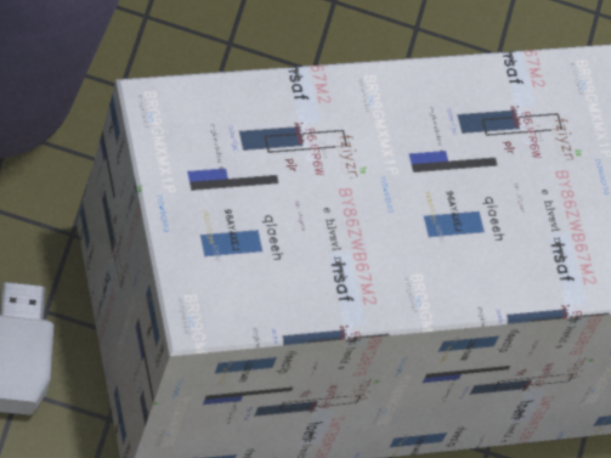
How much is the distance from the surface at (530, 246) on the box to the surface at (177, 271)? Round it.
~8 centimeters

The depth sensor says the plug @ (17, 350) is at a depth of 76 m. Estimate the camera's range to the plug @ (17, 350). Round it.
About 76 centimeters, going by the photo. Is 76 m a typo?

